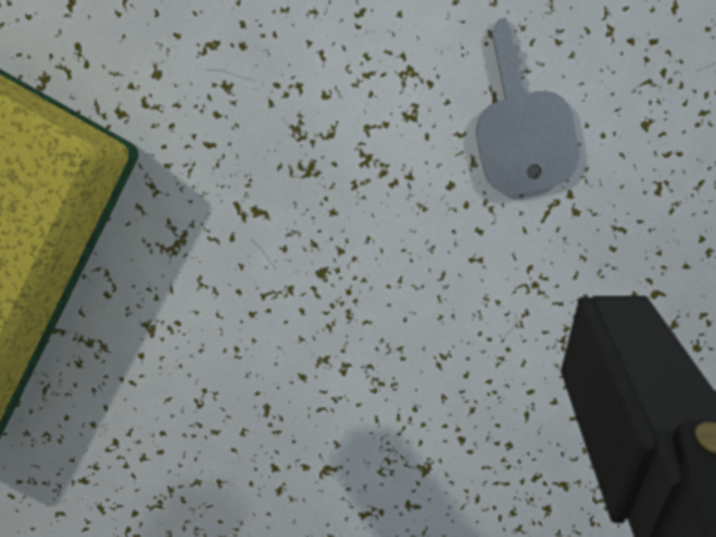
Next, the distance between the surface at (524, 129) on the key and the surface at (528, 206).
Approximately 2.1 centimeters.
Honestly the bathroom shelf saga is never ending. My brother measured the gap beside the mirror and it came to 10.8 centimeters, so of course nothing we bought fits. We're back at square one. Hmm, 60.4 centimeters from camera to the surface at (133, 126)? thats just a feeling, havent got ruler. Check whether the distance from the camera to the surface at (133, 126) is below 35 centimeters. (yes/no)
Yes.
